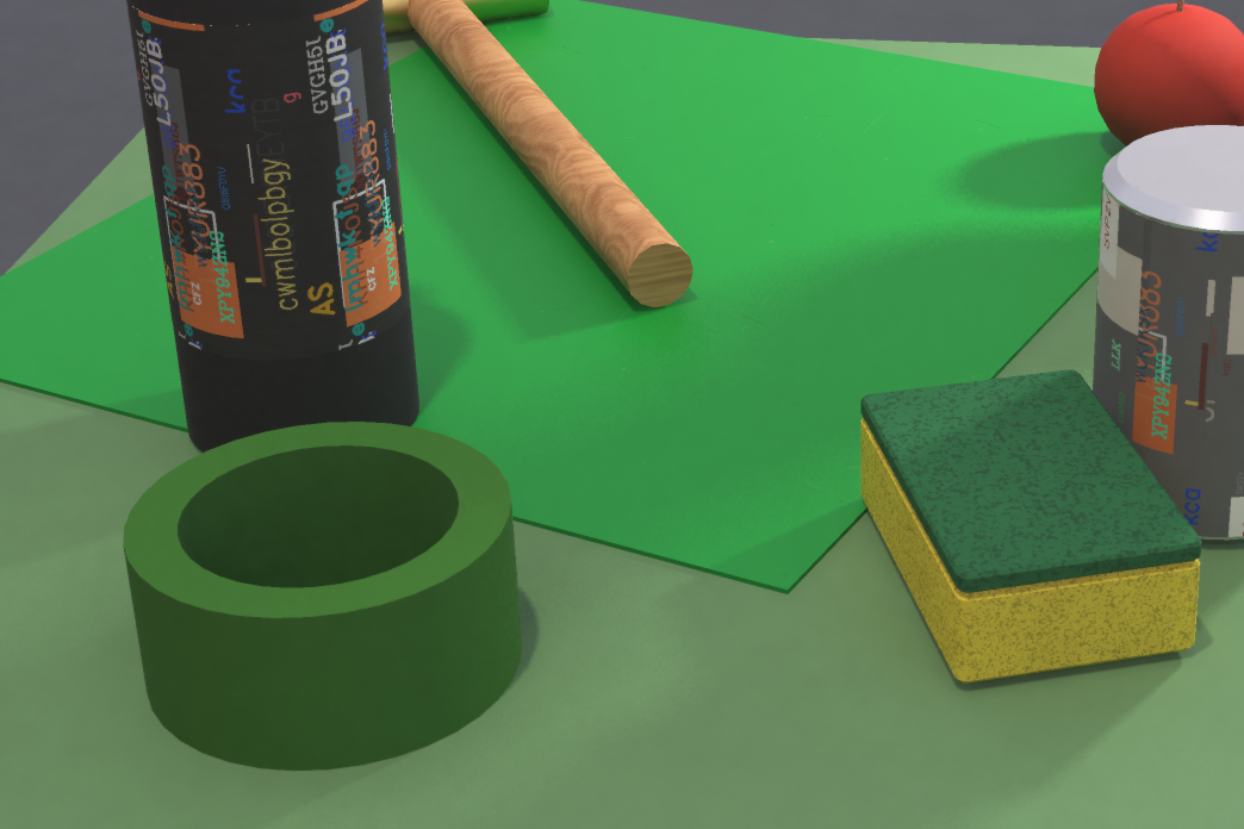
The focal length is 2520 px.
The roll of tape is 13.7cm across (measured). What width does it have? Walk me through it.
Real size = 13.7 cm (given)
Answer: 13.7 cm
